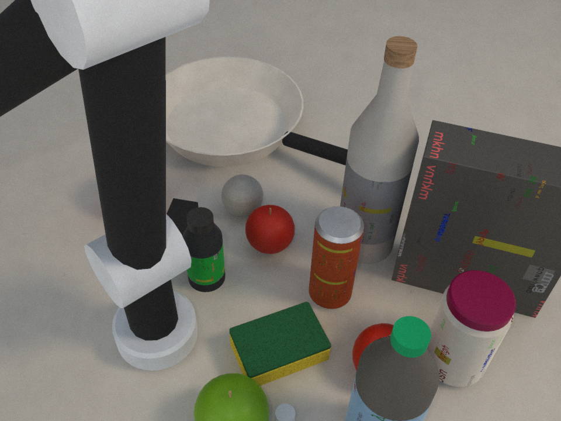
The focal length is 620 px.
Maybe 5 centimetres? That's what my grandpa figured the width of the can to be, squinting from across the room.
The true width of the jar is 6.8 centimetres.
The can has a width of 5.1 centimetres.
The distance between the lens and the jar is 59.9 centimetres.
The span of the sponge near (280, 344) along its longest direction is 10.2 centimetres.
